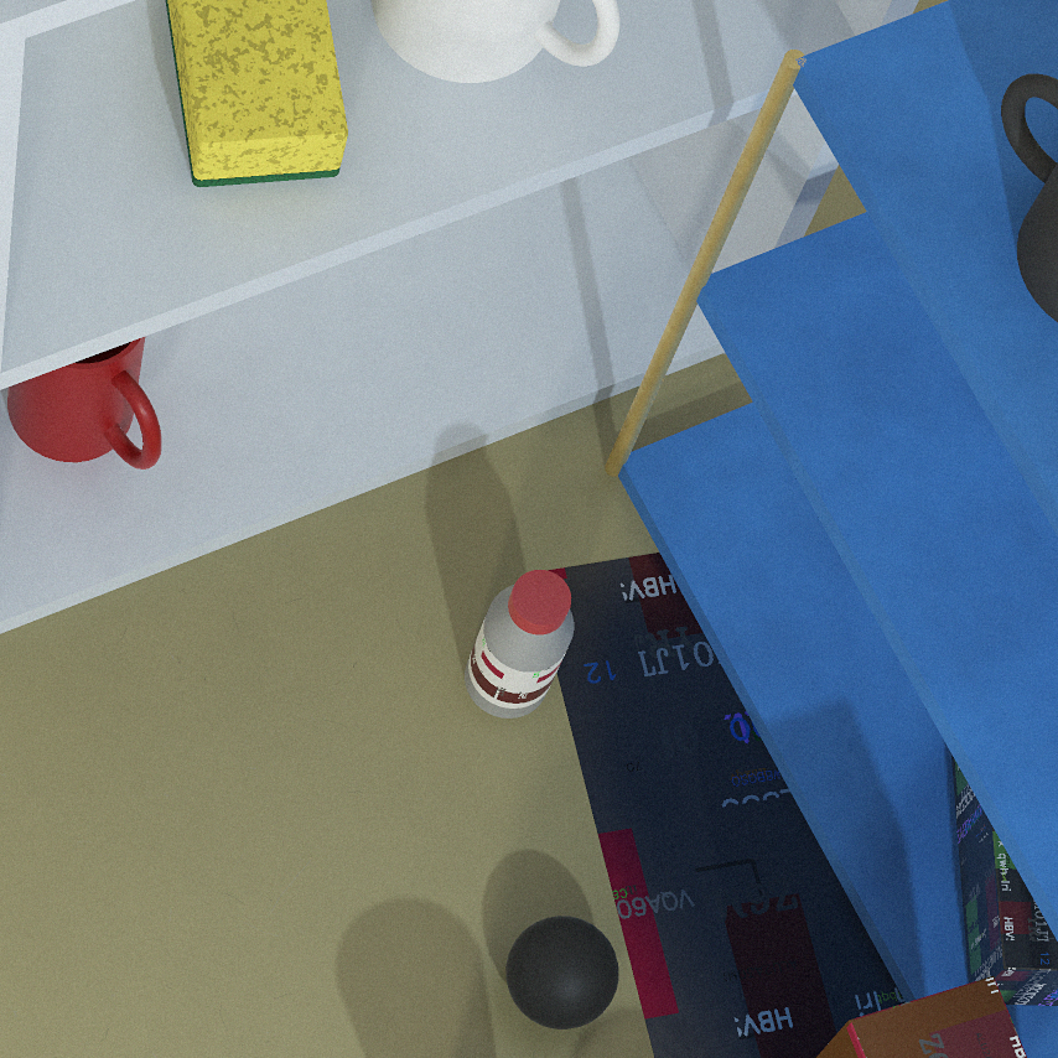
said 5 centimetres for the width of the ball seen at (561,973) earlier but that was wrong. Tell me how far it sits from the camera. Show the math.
Real span ≈ 5.5 cm
Edge pixels: (508, 984), (616, 960)
Apparent span = √((616 - 508)² + (984 - 960)²) = 111 px
Focal length ≈ 3750 px
Depth = focal length × real span / apparent span = 3750 × 5.5 / 111 = 185.8 cm
